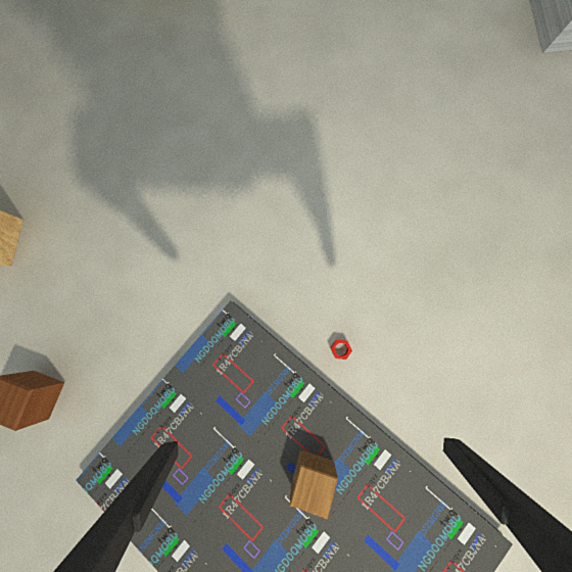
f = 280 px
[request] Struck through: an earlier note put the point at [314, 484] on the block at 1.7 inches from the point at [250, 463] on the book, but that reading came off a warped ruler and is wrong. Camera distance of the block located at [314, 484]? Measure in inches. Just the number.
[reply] 6.1
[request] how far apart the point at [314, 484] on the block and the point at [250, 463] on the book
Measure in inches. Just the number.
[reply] 1.8
